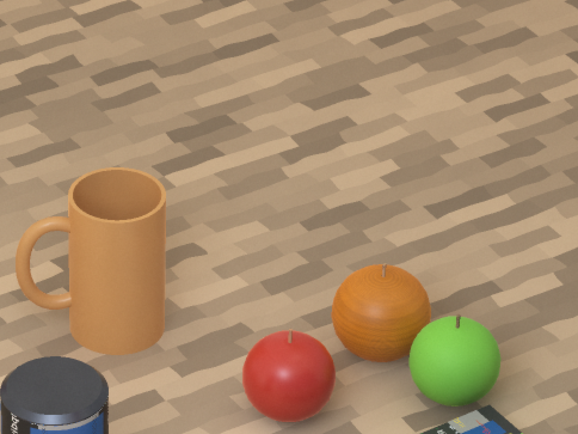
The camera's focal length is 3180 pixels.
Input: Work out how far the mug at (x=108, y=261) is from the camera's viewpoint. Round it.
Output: It's roughly 2.1 meters from the lens.
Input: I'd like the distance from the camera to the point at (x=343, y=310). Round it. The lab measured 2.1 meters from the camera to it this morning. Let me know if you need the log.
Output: You said it's 2.1 meters.
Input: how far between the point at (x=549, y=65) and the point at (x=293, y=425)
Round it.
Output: Straight line: 0.5 meters.
